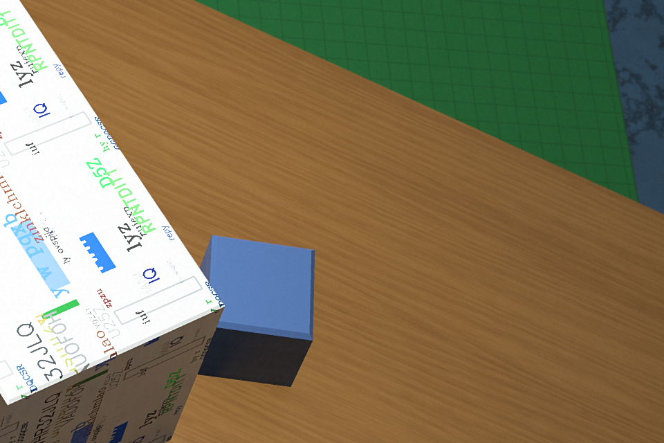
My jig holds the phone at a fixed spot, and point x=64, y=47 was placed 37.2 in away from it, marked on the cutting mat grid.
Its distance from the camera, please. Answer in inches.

37.2 in

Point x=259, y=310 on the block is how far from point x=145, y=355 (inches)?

3.2 in

